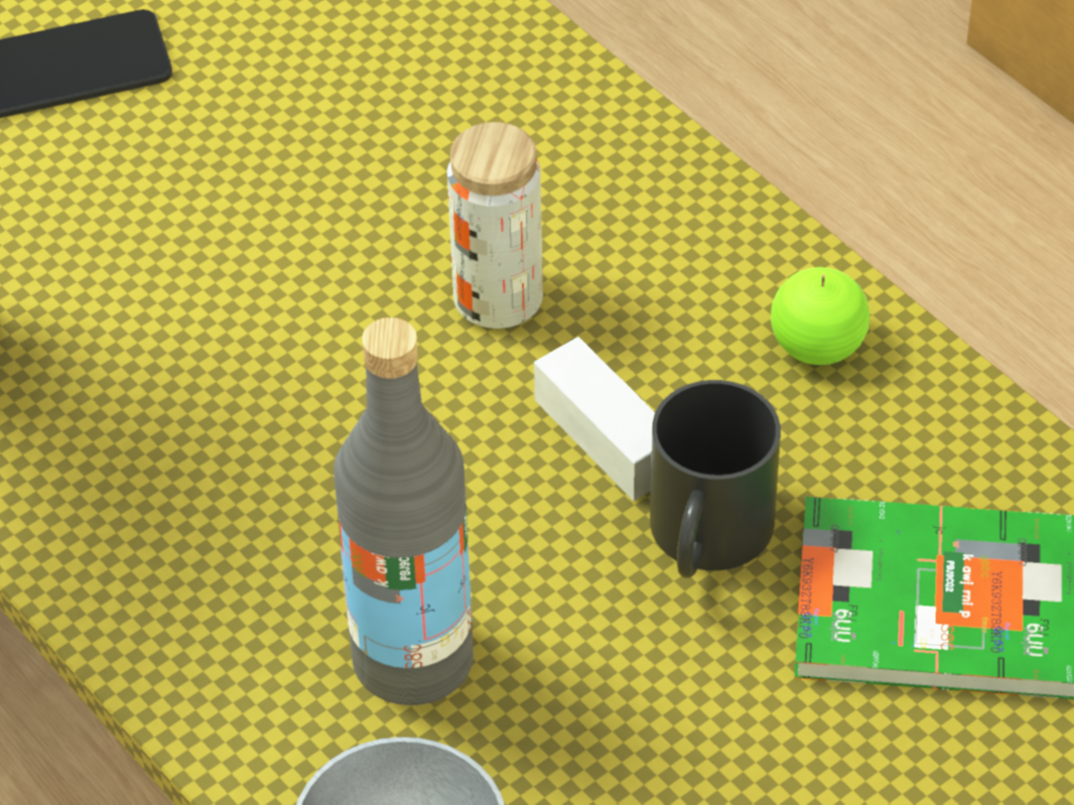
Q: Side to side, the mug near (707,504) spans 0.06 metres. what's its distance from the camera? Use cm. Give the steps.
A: Actual size = 6.0 cm (given)
Opposite edges: (651, 477), (777, 480)
Size in the image = sqrt((777 - 651)^2 + (480 - 477)^2) = 126 px
Focal length: about 3280 px
Distance from the camera = focal length * actual size / size in the image = 3280 * 6.0 / 126 = 156.2 cm
